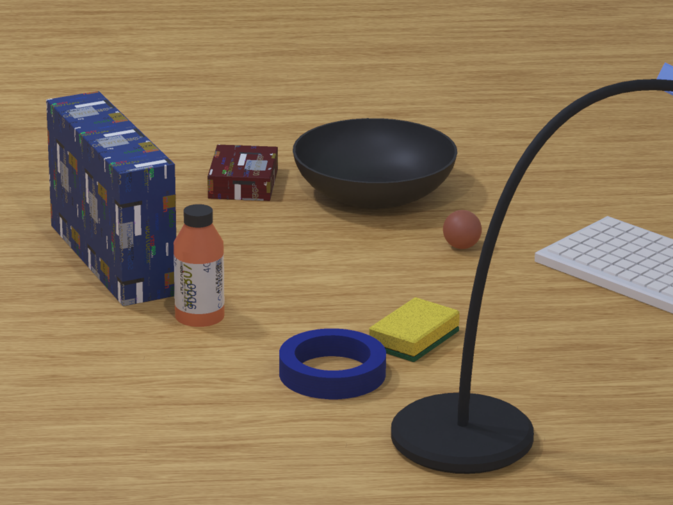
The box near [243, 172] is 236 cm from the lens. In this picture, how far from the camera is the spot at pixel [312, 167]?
239 cm

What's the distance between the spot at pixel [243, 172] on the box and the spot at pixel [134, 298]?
23 cm

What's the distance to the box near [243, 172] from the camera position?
236 cm

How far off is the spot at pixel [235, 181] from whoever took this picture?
235 cm

